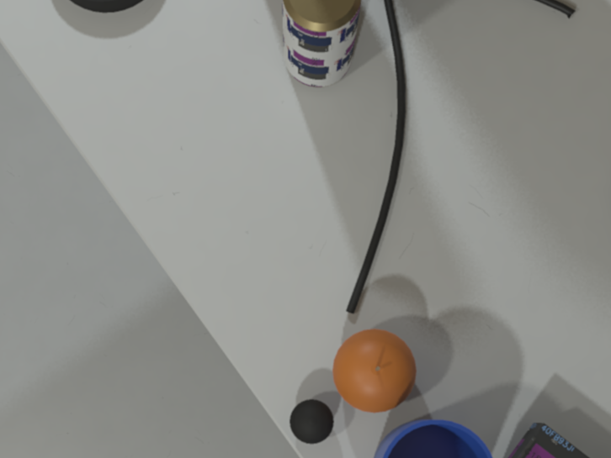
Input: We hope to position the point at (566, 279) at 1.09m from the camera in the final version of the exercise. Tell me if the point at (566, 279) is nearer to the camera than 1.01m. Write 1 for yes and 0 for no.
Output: 1
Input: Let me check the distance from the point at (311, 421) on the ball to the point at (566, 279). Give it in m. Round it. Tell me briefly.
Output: About 0.22m.
